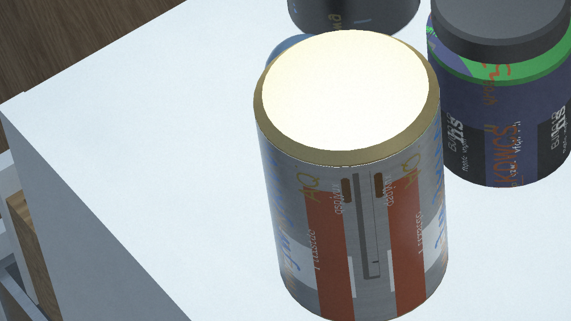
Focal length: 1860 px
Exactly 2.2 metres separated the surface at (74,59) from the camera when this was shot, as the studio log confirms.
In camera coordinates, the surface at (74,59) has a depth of 2.2 metres.
